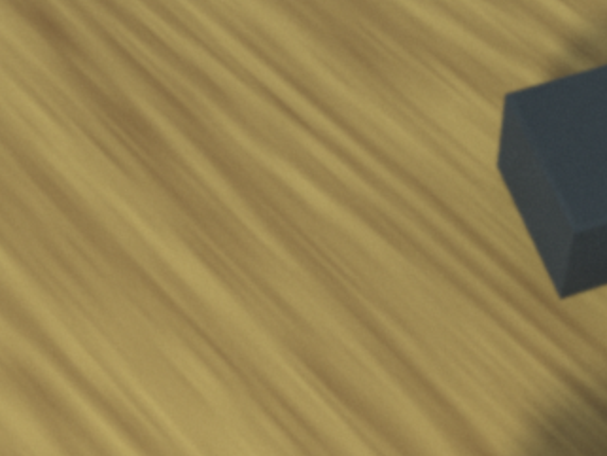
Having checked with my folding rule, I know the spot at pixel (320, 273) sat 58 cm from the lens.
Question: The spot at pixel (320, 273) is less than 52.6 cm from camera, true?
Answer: No.

